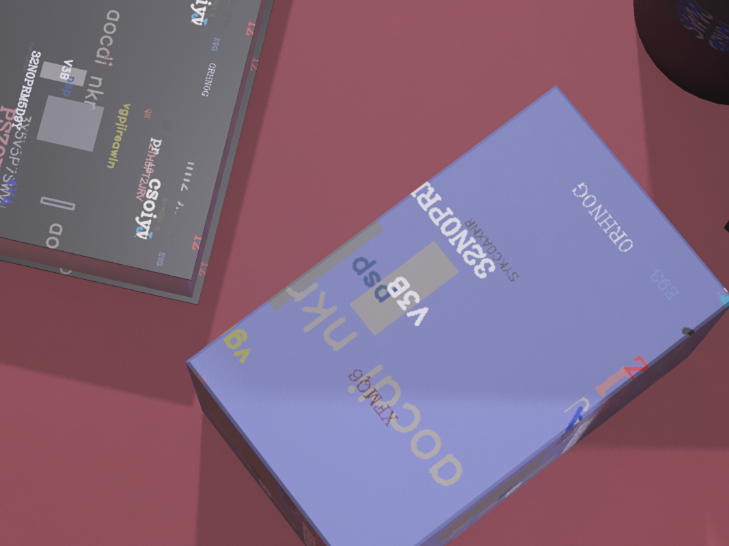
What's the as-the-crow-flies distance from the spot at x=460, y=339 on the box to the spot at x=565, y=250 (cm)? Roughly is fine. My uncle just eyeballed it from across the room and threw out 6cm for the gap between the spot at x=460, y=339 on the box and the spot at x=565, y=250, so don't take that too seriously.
A string stretched from the spot at x=460, y=339 on the box to the spot at x=565, y=250 would measure 3cm.
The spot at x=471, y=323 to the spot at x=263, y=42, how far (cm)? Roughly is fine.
The 3D distance between the spot at x=471, y=323 and the spot at x=263, y=42 comes to 13cm.
